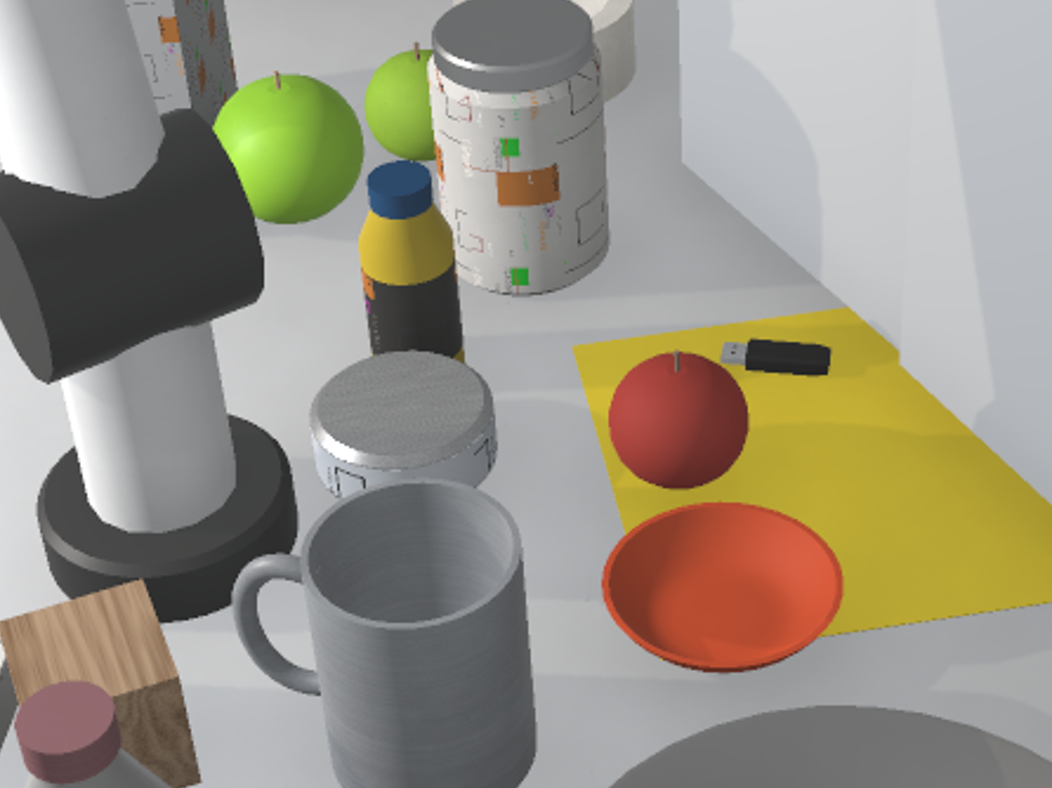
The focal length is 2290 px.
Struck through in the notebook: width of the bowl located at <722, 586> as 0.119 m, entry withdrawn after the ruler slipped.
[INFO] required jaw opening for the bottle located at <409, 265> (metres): 0.044
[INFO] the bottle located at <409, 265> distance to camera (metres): 1.064
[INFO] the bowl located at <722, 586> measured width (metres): 0.1
